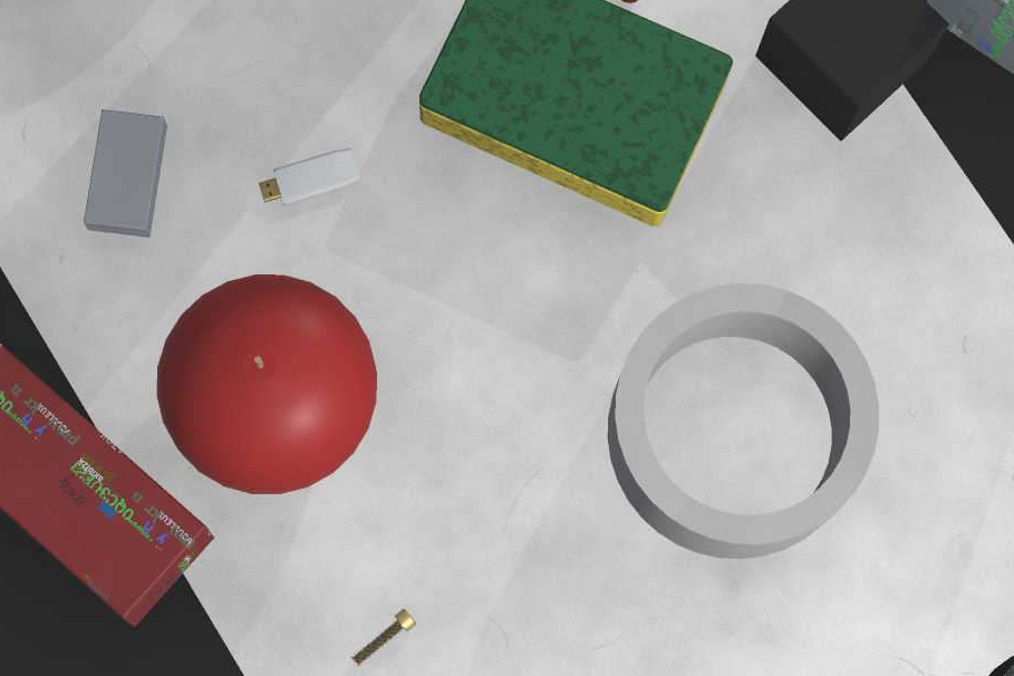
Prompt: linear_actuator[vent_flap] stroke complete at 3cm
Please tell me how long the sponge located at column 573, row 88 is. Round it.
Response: around 10cm

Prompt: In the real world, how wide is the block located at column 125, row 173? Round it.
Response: around 3cm

